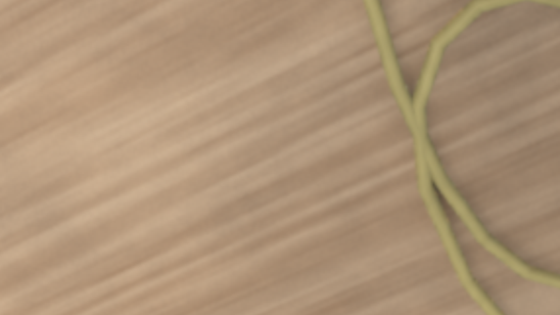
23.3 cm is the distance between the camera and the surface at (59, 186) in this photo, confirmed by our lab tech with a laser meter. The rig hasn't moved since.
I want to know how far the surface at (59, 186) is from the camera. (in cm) 23.3 cm
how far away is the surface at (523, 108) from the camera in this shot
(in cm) roughly 22.6 cm
